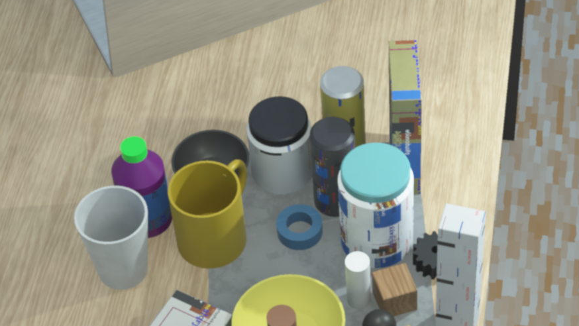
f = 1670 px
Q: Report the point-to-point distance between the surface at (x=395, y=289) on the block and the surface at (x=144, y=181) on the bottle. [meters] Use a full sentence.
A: The 3D distance between the surface at (x=395, y=289) on the block and the surface at (x=144, y=181) on the bottle comes to 0.32 metres.
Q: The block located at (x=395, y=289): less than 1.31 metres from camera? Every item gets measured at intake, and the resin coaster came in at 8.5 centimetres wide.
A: no
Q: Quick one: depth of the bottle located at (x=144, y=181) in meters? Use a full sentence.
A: The camera is separated from the bottle located at (x=144, y=181) by 1.97 metres.
